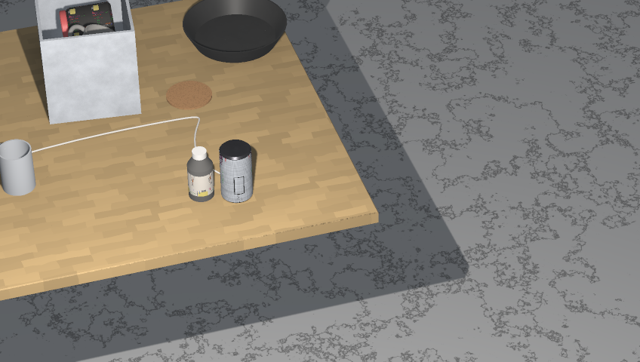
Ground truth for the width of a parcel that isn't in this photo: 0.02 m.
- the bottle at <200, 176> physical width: 0.05 m
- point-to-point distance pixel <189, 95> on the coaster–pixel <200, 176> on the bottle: 0.37 m
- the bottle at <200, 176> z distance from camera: 3.83 m
